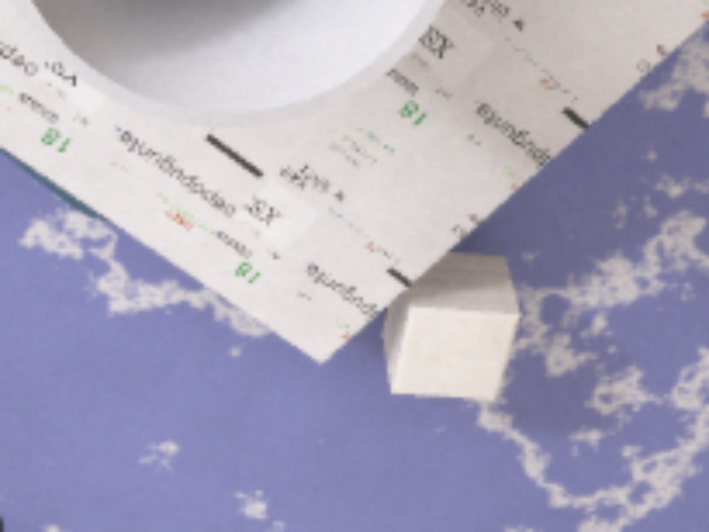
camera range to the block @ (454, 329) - 412 millimetres
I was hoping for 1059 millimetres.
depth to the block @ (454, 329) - 412 millimetres
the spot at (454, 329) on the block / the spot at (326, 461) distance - 83 millimetres
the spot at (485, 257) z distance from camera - 433 millimetres
